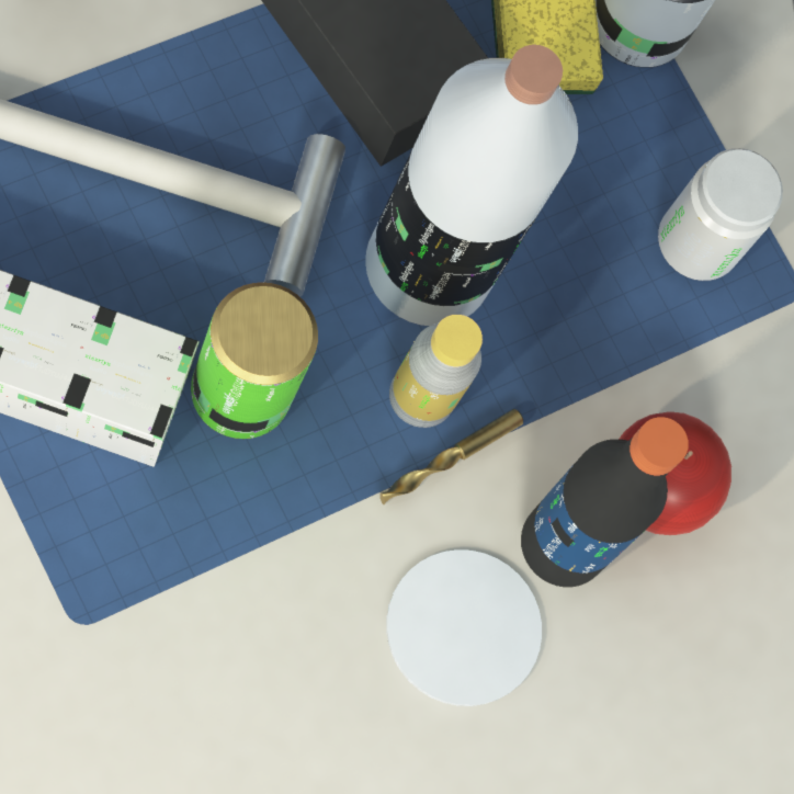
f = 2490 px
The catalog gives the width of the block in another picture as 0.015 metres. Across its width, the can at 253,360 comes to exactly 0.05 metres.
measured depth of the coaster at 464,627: 1.25 metres
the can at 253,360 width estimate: 0.05 metres
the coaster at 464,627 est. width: 0.08 metres
